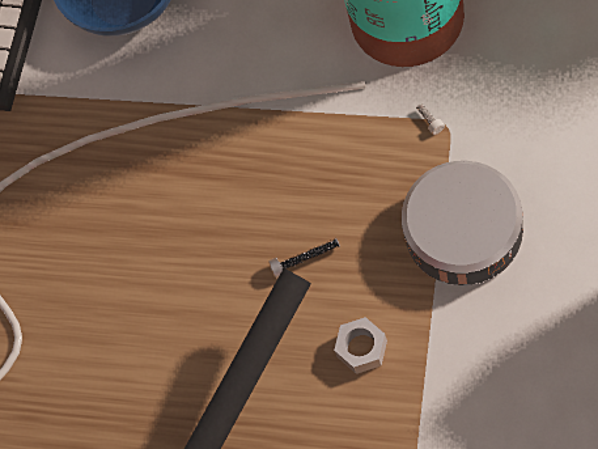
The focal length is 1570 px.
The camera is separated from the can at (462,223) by 1100 millimetres.
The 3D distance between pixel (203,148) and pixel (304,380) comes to 200 millimetres.
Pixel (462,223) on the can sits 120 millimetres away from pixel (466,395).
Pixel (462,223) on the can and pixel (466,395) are 120 millimetres apart.
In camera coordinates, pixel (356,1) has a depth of 1126 millimetres.
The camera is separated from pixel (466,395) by 1092 millimetres.
